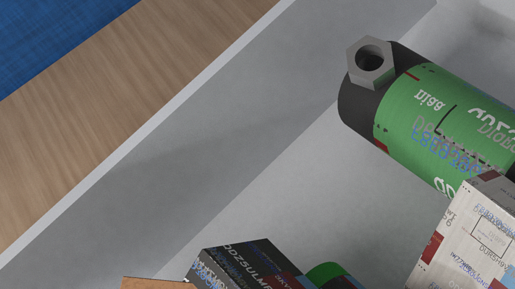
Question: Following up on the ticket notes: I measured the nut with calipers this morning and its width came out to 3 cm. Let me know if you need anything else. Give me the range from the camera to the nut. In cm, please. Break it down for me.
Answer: Actual span ≈ 3.0 cm, as given
Edge pixels: (347, 66), (393, 59)
Apparent span = √((393 - 347)² + (66 - 59)²) = 47 px
Focal length ≈ 840 px
Depth = focal length × actual span / apparent span = 840 × 3.0 / 47 = 53.6 cm
